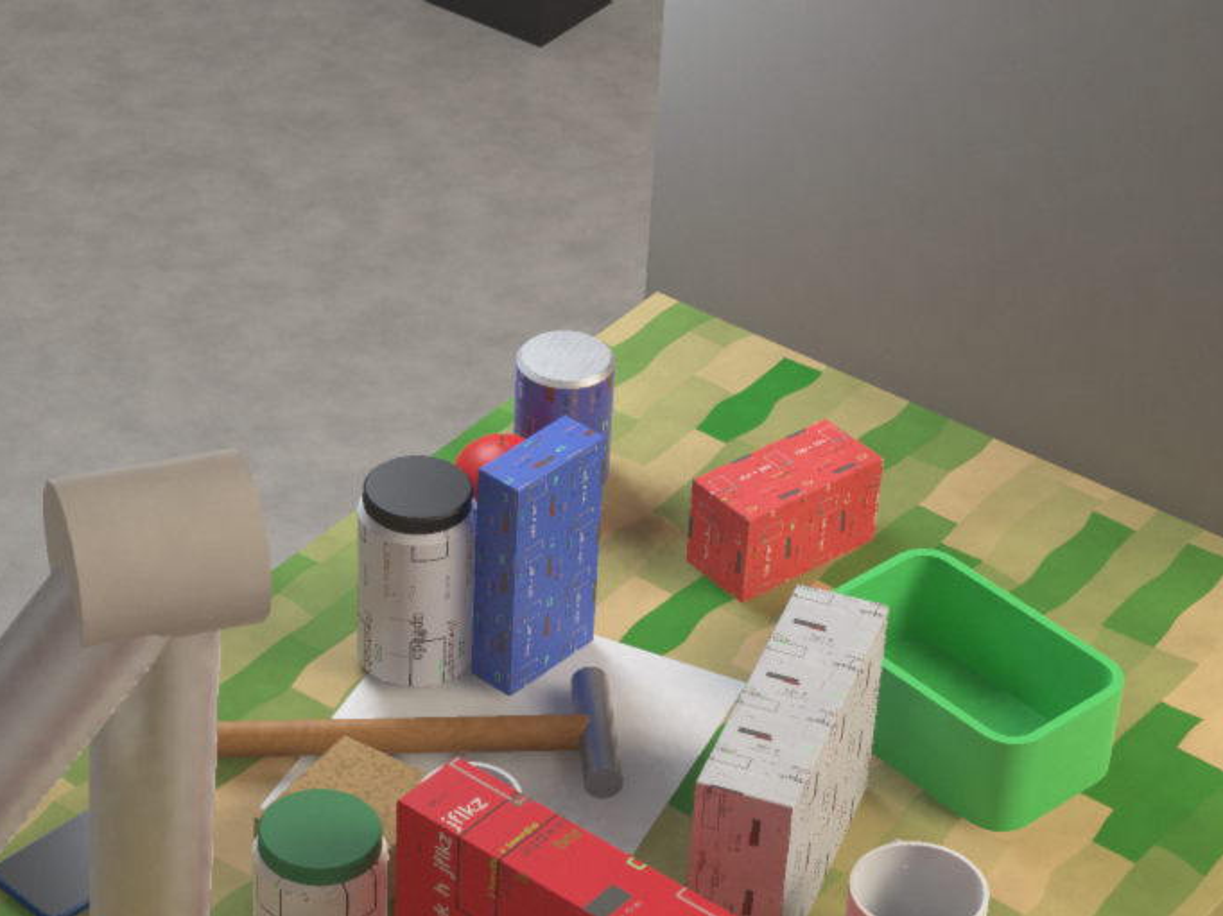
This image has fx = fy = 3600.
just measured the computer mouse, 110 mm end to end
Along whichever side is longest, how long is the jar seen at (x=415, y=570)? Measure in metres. Roughly 0.16 m
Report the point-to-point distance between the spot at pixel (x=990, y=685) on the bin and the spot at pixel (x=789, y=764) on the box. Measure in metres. Roughly 0.36 m
